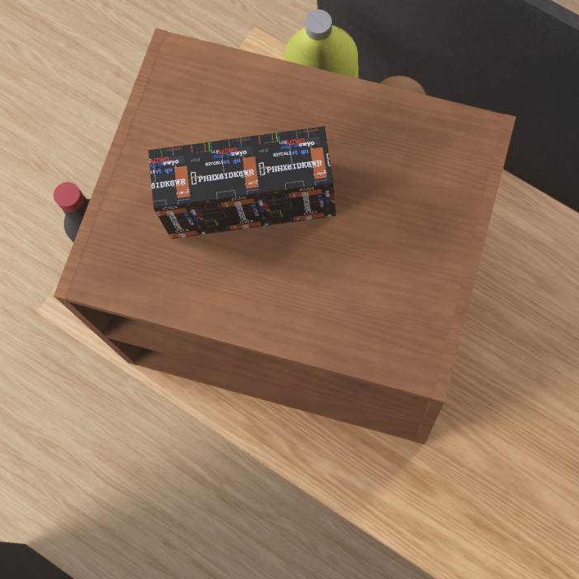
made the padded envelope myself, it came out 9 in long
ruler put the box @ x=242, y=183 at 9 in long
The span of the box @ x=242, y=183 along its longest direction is 9 in.
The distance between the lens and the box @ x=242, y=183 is 50 in.
